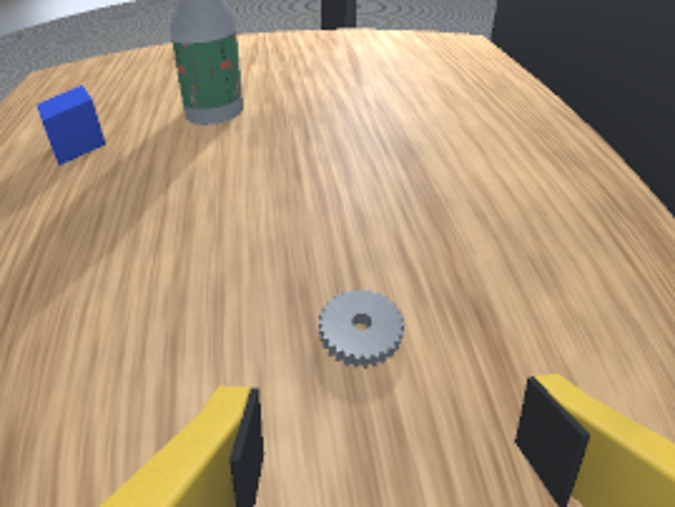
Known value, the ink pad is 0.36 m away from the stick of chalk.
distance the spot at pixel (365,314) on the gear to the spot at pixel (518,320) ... 0.08 m.
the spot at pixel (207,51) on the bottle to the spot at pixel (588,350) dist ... 0.32 m.
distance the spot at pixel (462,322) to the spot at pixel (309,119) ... 0.22 m.
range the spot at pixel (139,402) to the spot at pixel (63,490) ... 0.05 m.
